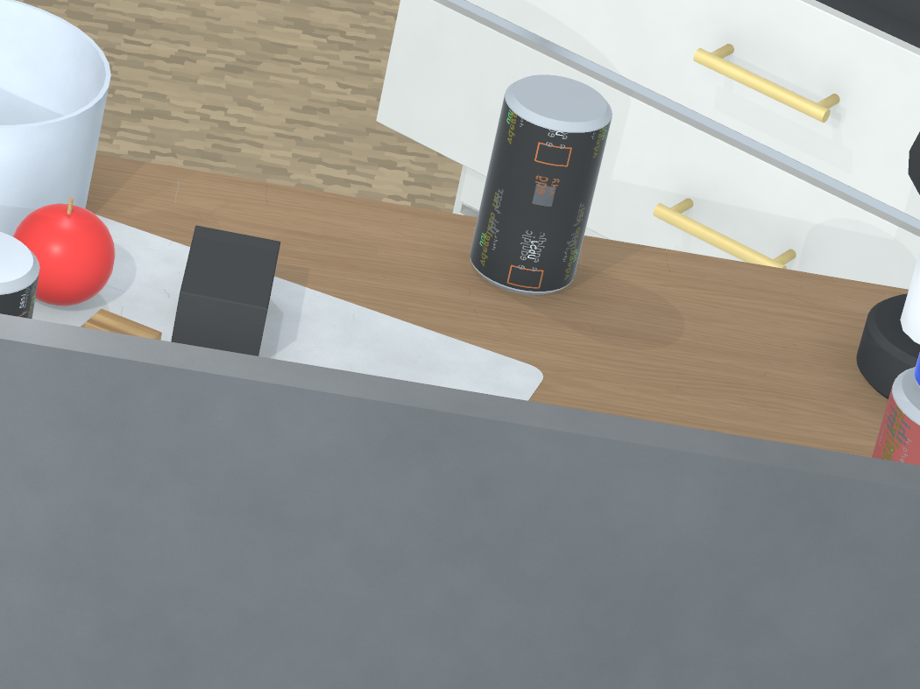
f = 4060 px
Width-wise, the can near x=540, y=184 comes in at 0.07m.
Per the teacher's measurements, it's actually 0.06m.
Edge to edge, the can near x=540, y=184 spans 0.06m.
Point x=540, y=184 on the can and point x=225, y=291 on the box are 0.2m apart.
